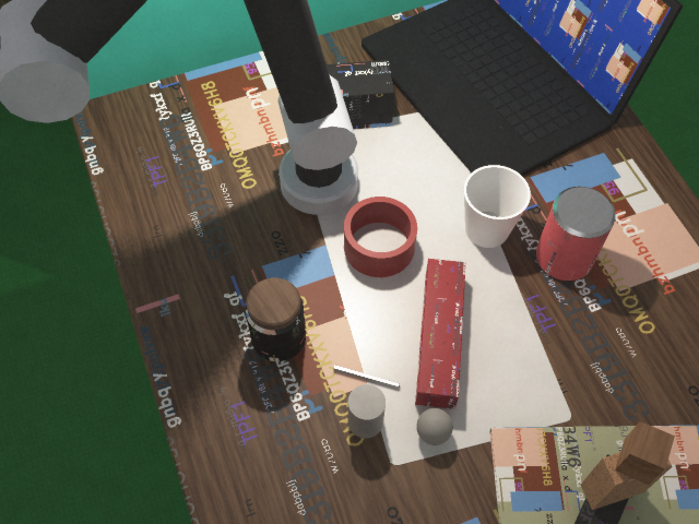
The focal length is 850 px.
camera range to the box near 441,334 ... 99.5 centimetres
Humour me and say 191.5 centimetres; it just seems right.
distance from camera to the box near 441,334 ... 99.5 centimetres
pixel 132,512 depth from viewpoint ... 175.5 centimetres
